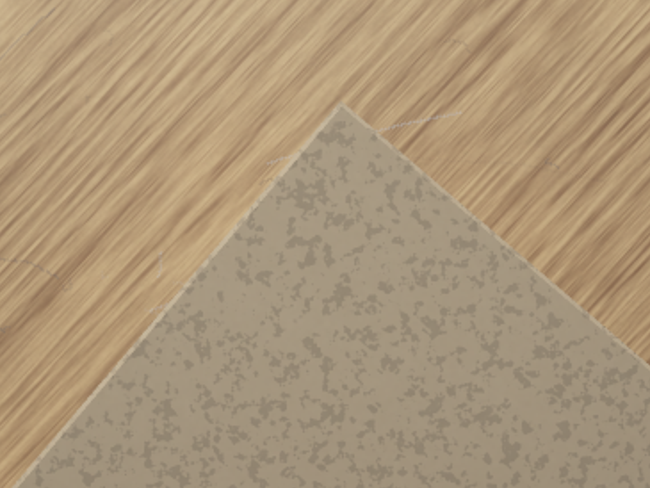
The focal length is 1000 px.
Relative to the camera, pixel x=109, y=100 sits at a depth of 0.216 meters.
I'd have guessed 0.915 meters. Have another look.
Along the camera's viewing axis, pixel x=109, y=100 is 0.216 meters out.
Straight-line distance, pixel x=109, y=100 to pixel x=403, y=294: 0.087 meters.
